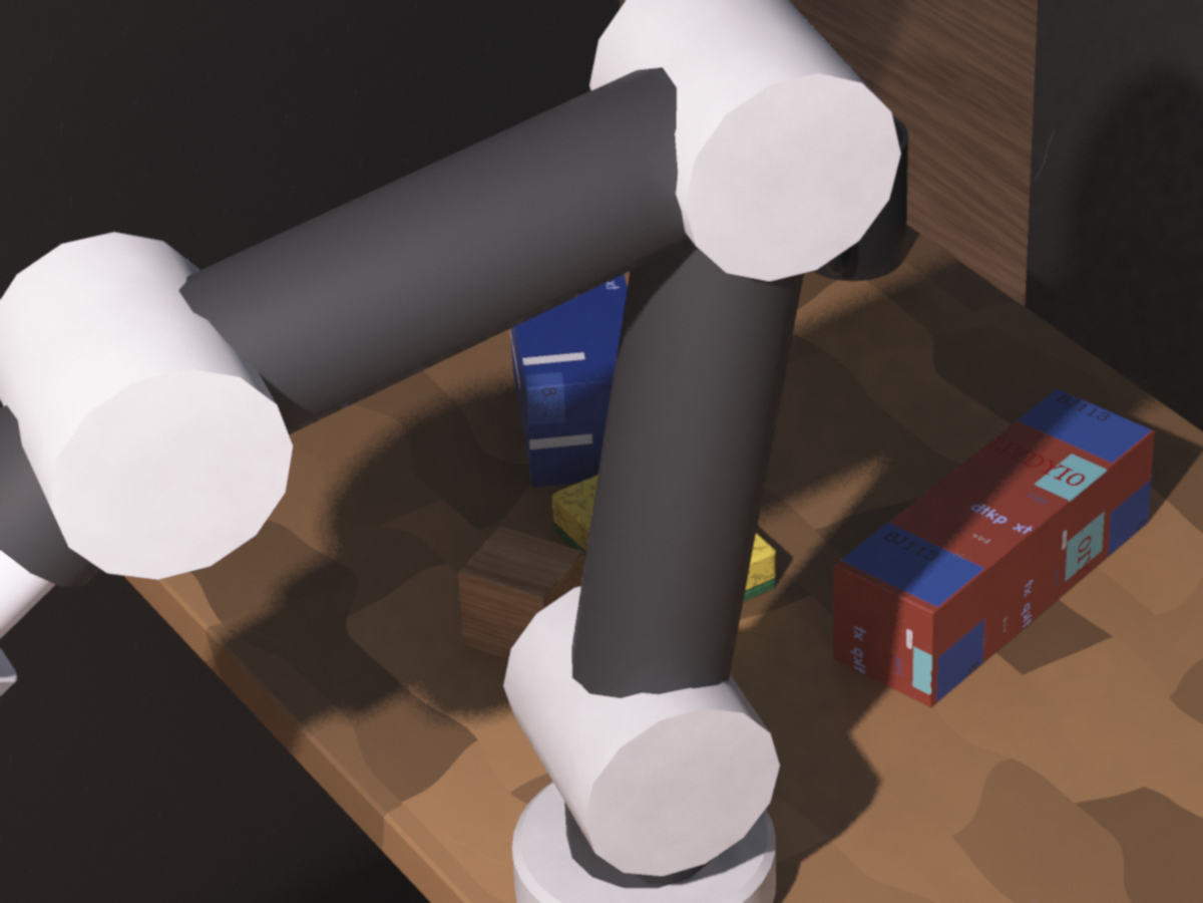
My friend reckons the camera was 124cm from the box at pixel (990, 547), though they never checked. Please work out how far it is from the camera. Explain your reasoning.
Physical span ≈ 9.0 cm
Opposite edges: (939, 482), (1047, 608)
Apparent span = sqrt((1047 - 939)^2 + (608 - 482)^2) = 166 px
Focal length ≈ 3610 px
Distance from the camera = focal length * physical span / apparent span = 3610 * 9.0 / 166 = 195.7 cm
